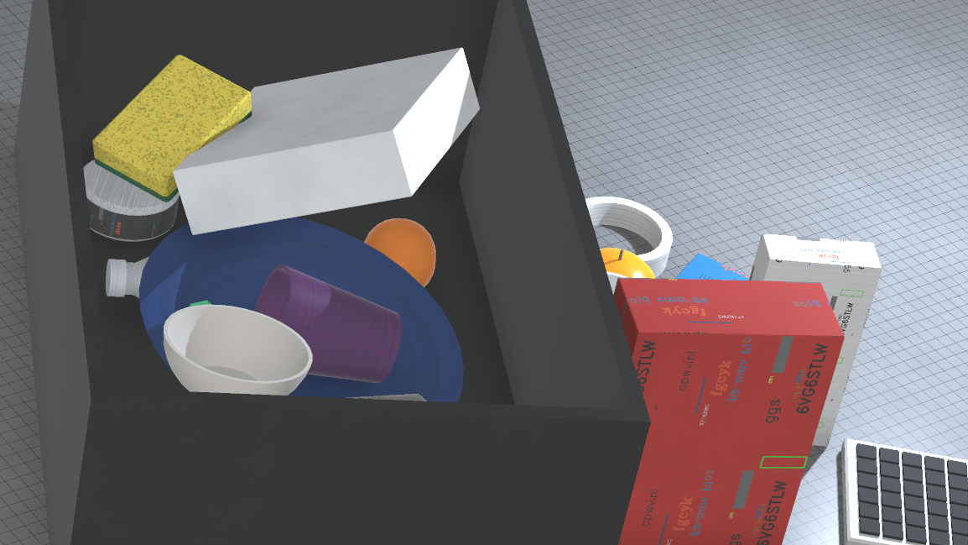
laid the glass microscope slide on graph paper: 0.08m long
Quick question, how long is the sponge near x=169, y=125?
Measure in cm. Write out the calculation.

Depth ≈ 281.5 cm
Endpoints: (123, 179), (221, 76)
Apparent size = sqrt((221 - 123)^2 + (179 - 76)^2) = 142 px
Focal length ≈ 3550 px
Real size = depth * apparent size / focal length = 281.5 * 142 / 3550 = 11.3 cm
